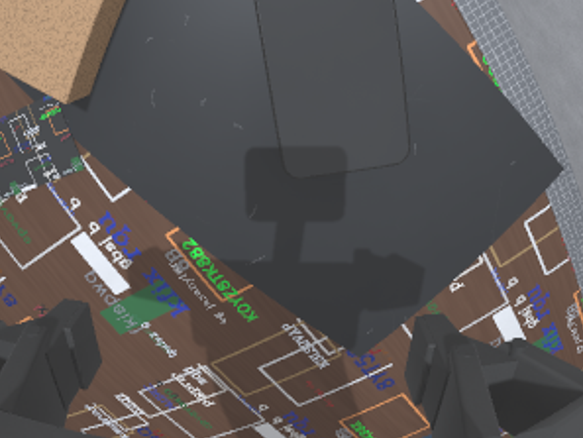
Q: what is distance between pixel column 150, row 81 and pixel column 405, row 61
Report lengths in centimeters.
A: 15.2
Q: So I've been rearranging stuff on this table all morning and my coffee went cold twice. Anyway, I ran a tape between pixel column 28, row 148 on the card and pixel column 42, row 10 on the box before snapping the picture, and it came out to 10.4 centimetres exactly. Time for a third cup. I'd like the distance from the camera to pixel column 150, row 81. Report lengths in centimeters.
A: 24.6
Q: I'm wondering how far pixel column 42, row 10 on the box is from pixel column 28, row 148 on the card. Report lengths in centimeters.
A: 10.4
